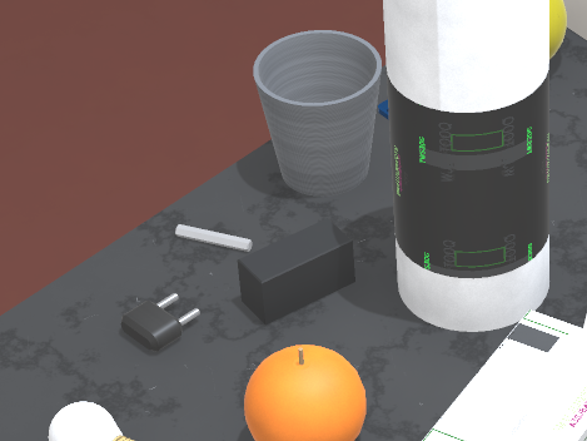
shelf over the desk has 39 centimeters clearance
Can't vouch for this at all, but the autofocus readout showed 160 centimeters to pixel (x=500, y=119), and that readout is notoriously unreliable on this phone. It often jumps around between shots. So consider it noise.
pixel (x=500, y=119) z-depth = 133 centimeters
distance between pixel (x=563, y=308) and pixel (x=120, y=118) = 145 centimeters
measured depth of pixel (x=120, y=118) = 284 centimeters
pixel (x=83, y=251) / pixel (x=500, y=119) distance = 137 centimeters
